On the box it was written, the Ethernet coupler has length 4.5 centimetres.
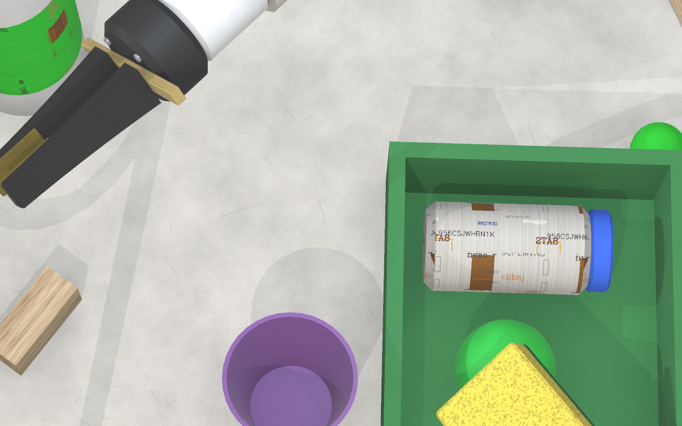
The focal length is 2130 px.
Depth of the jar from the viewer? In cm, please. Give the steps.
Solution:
True size ≈ 12.8 cm
Opposite edges: (422, 245), (613, 251)
Size in pixels = √((613 − 422)² + (251 − 245)²) = 191 px
Distance = focal length × true size ÷ size in pixels = 2130 × 12.8 ÷ 191 = 142.7 cm
